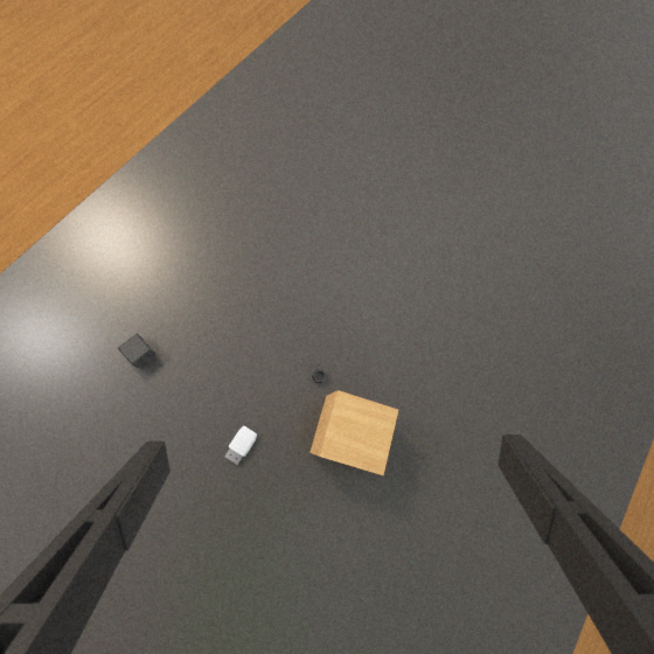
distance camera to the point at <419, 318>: 44 cm
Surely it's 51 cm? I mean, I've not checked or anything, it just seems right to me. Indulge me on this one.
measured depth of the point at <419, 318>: 44 cm
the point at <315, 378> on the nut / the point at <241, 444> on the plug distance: 9 cm
